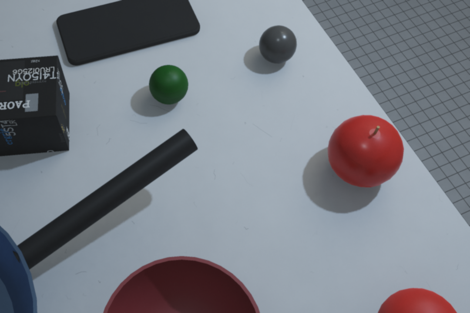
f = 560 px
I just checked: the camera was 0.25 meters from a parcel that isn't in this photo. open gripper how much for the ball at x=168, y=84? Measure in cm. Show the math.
Distance ≈ 54.9 cm
Edges: (149, 84), (188, 84)
Span in pixels = 188 - 149 = 39 px
True span = distance * span in pixels / focal length = 54.9 * 39 / 560 = 3.8 cm
